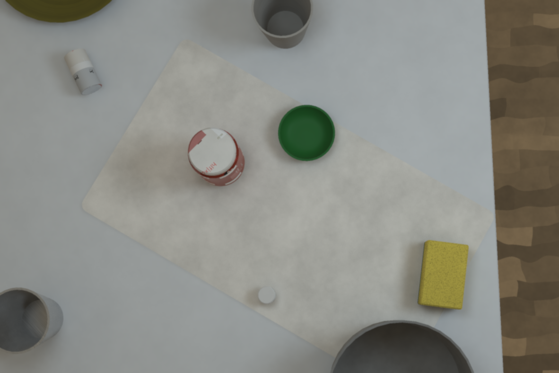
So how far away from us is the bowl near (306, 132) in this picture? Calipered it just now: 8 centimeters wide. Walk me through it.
Actual size ≈ 8.0 cm (from the question)
Edge pixels: (278, 132), (335, 132)
Size in the image = 335 - 278 = 57 px
Focal length ≈ 880 px
Depth = focal length * actual size / size in the image = 880 * 8.0 / 57 = 123.5 cm
